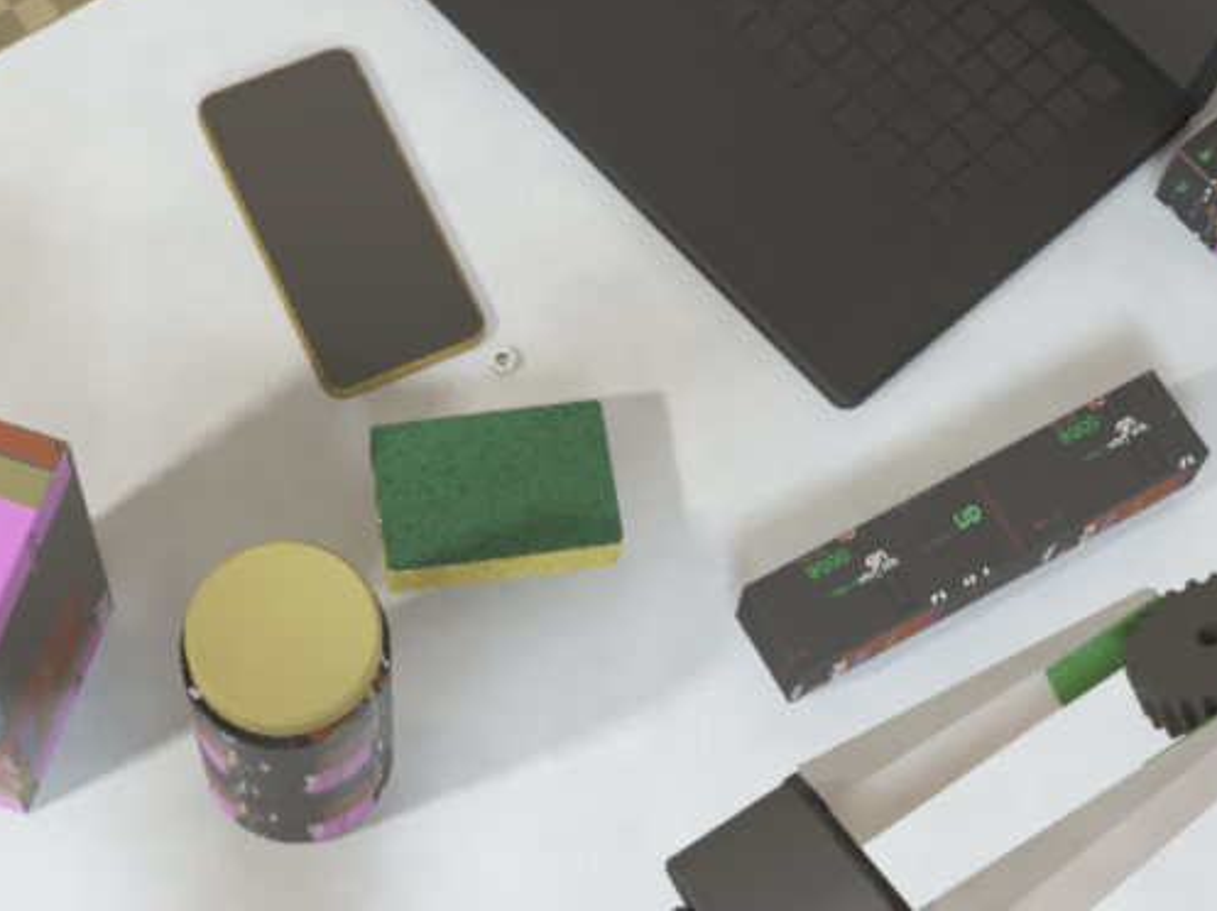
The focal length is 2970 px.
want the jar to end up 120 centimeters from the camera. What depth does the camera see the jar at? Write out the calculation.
Physical size ≈ 7.0 cm
Edge pixels: (192, 708), (391, 675)
Size in the image = √((391 - 192)² + (708 - 675)²) = 202 px
Depth = focal length × physical size / size in the image = 2970 × 7.0 / 202 = 102.9 cm
